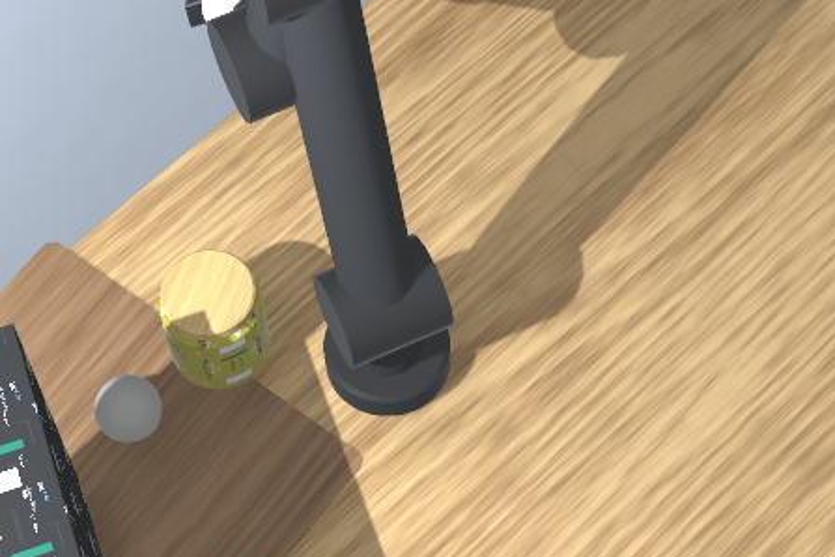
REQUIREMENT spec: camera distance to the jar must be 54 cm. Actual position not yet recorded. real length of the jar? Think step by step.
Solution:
Distance ≈ 179.4 cm
Opposite edges: (198, 253), (231, 385)
Apparent span = √((231 - 198)² + (385 - 253)²) = 136 px
Focal length ≈ 2140 px
Physical span = distance · apparent span / focal length = 179.4 · 136 / 2140 = 11.4 cm
